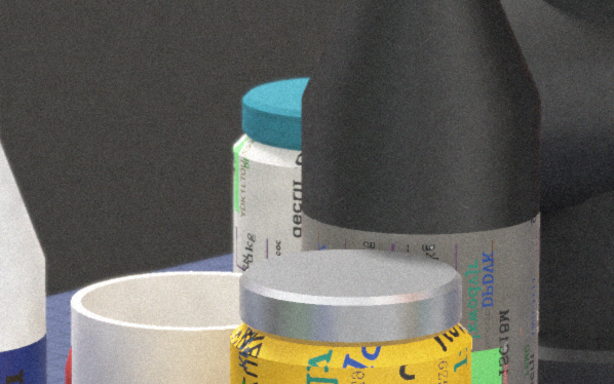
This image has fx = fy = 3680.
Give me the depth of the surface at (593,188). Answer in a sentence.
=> I'd estimate 145.9 centimeters.
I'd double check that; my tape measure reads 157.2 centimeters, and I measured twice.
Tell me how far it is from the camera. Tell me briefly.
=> 157.2 centimeters from the camera.
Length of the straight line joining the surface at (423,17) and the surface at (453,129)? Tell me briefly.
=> Straight line: 3.9 centimeters.
